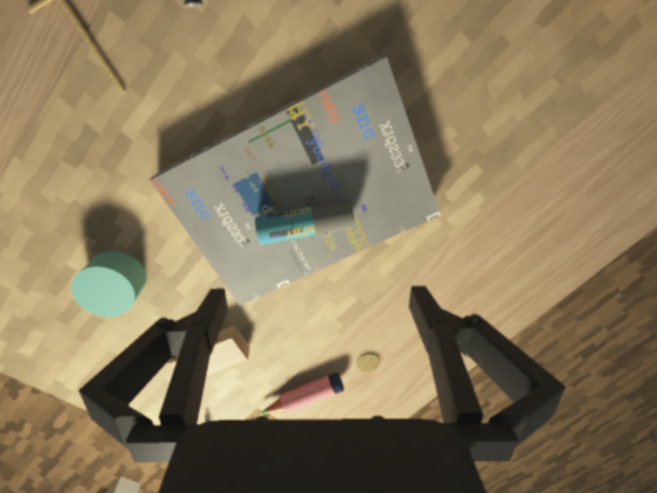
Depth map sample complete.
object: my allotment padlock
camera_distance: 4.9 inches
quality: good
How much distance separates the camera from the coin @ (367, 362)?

14.2 inches

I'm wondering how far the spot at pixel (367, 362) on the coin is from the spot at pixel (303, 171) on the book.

8.5 inches

